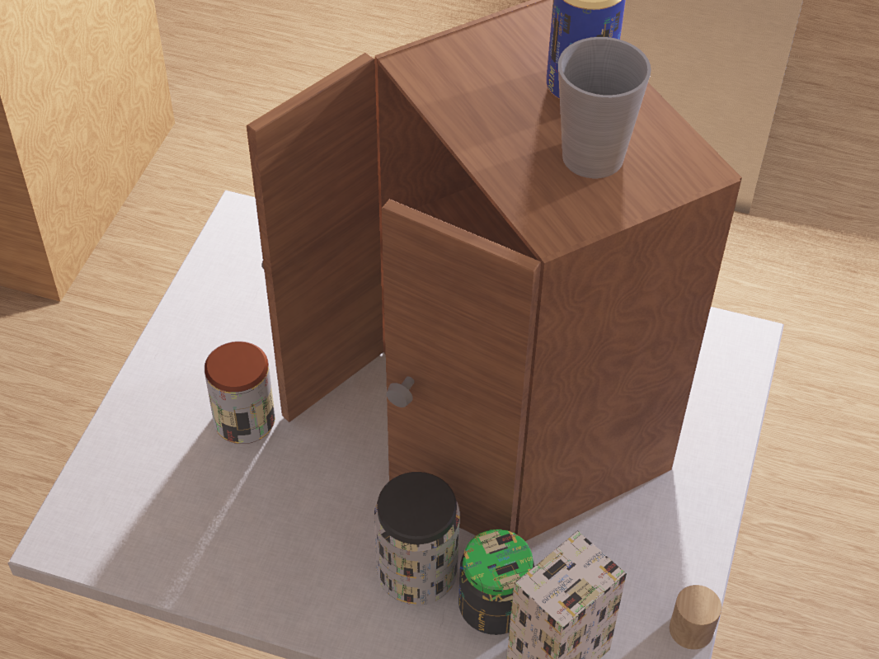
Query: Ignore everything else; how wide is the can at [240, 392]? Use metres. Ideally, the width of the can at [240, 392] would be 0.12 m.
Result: 0.07 m
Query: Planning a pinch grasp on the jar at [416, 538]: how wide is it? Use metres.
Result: 0.09 m
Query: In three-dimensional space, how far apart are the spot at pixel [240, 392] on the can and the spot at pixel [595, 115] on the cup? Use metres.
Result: 0.58 m
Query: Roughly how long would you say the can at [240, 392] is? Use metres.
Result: 0.12 m
